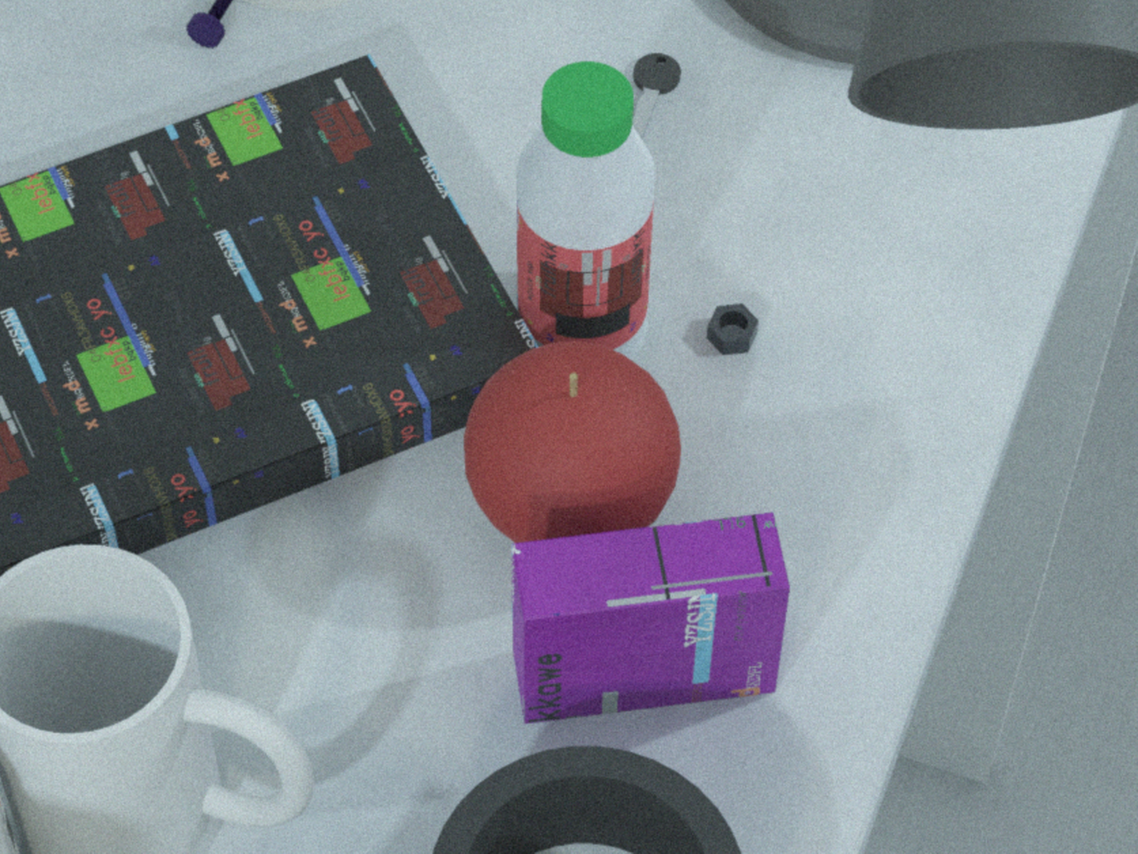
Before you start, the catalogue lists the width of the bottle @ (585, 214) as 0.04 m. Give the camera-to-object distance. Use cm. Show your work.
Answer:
Physical span ≈ 4.0 cm (given)
Edge pixels: (516, 206), (651, 212)
Apparent span = sqrt((651 - 516)^2 + (212 - 206)^2) = 135 px
Focal length ≈ 3000 px
Distance = focal length * physical span / apparent span = 3000 * 4.0 / 135 = 88.9 cm
